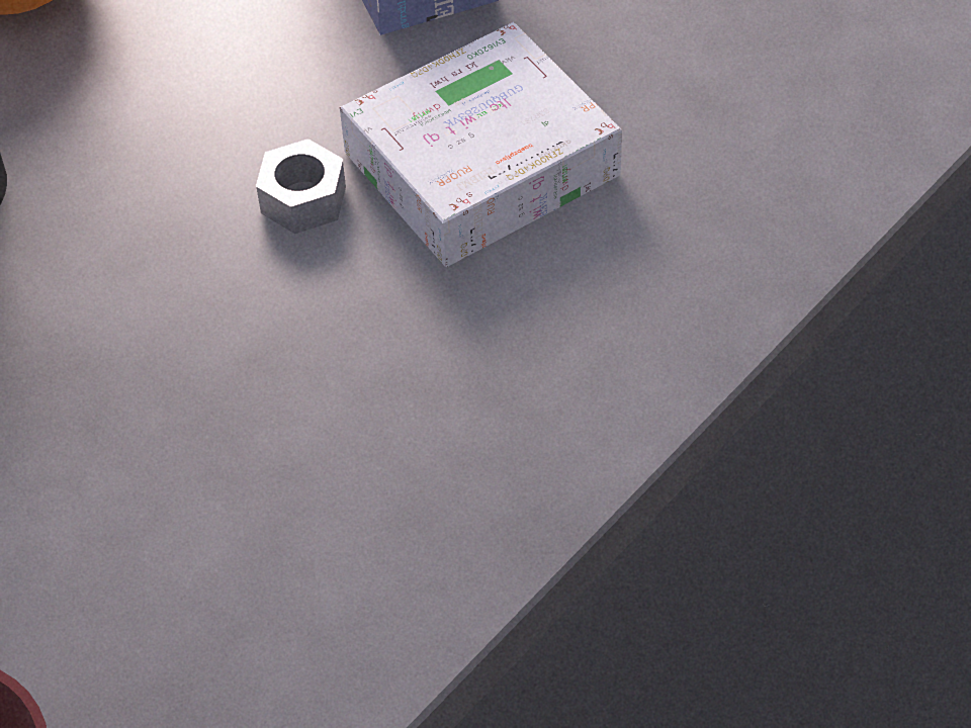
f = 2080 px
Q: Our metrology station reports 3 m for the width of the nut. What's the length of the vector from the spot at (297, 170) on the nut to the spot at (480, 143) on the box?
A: roughly 8 centimeters
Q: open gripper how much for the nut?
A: Roughly 3 centimeters. The 3 m figure must have the wrong number or unit.
